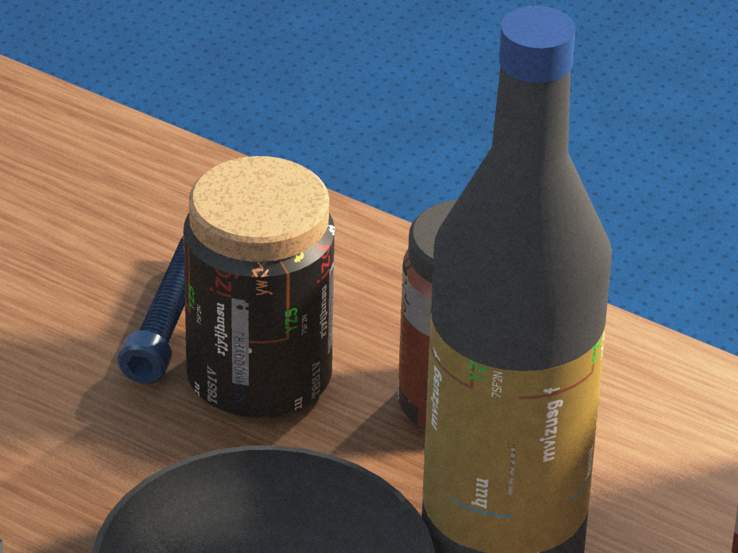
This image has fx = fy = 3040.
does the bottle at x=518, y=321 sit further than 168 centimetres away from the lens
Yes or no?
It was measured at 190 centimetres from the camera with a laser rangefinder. Yes
